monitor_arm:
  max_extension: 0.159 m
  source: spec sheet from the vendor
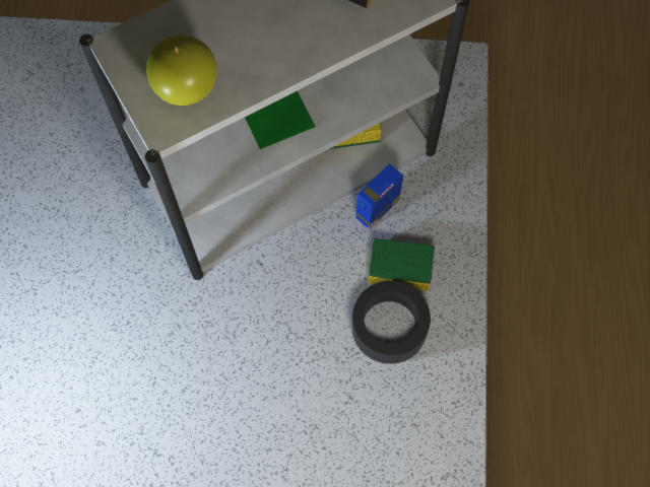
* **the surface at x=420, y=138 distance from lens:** 1.461 m
